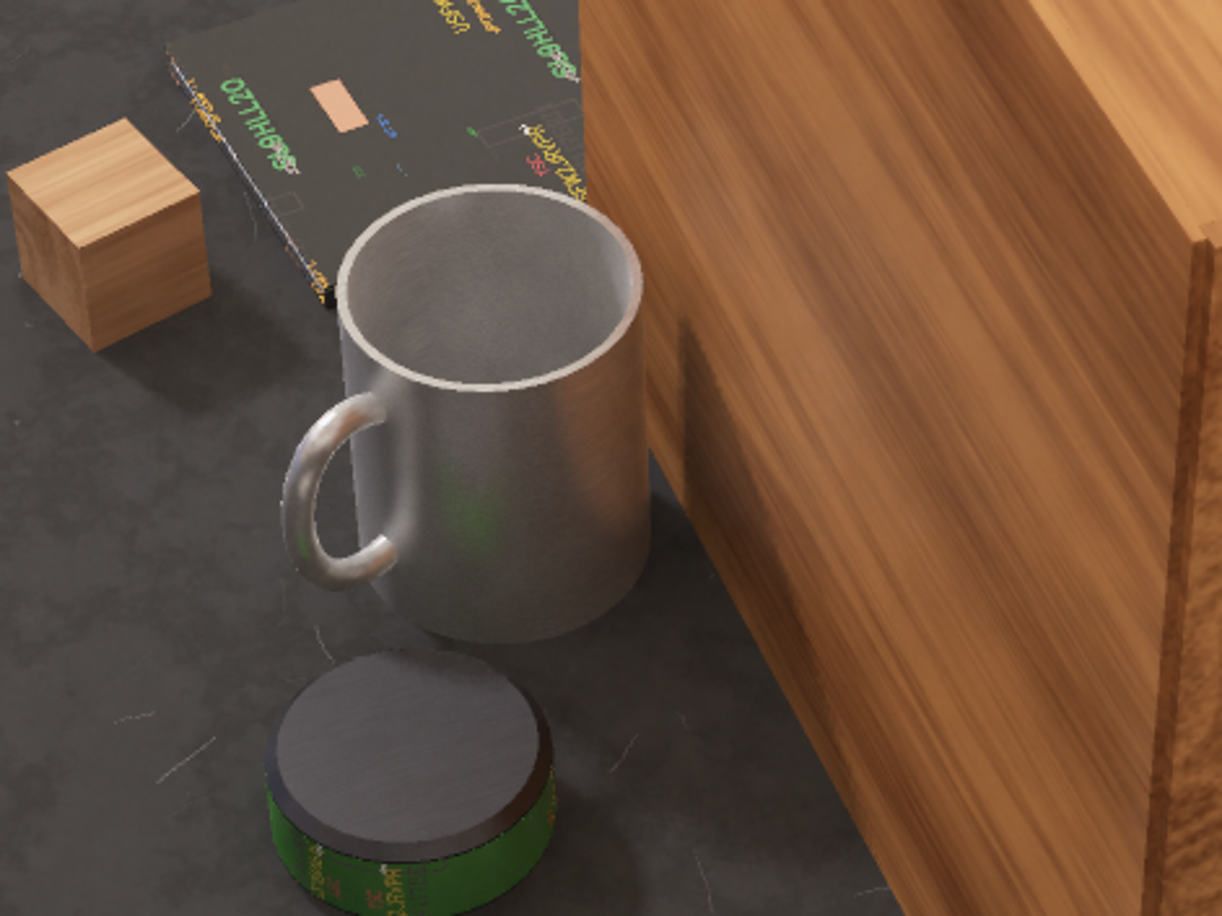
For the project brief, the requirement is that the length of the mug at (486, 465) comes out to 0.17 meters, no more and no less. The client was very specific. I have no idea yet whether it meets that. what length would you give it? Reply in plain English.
The span of the mug at (486, 465) along its longest direction is 0.14 meters.
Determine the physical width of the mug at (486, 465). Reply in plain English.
The mug at (486, 465) has a width of 0.1 meters.
